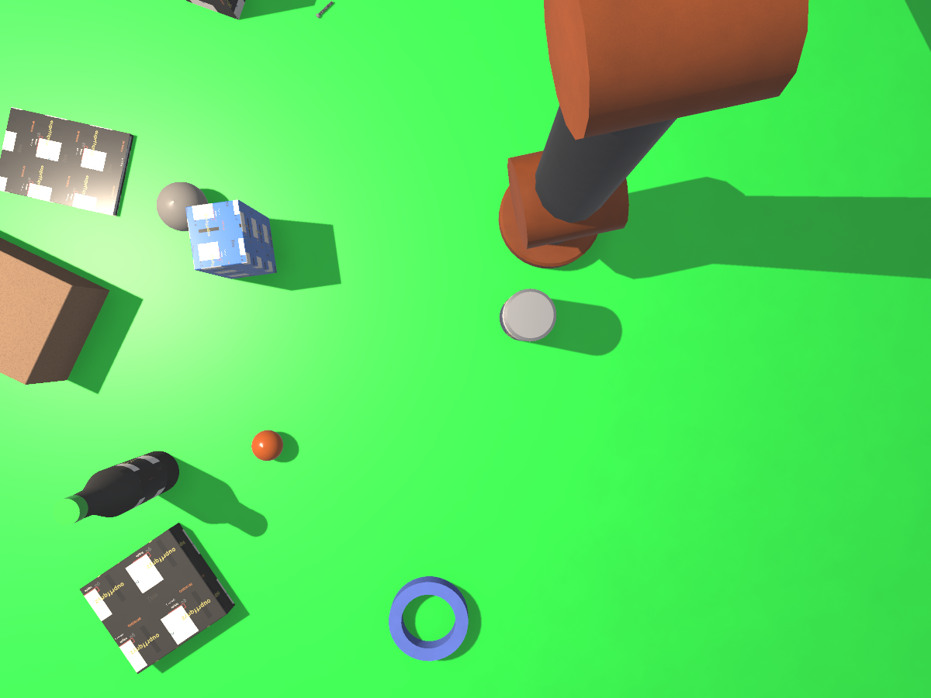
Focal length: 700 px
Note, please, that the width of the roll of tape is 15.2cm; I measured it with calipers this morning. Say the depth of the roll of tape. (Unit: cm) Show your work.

Real size = 15.2 cm (from the question)
Edges: (389, 618), (467, 618)
Size in pixels = 467 - 389 = 78 px
Distance from the camera = focal length * real size / size in pixels = 700 * 15.2 / 78 = 136.4 cm
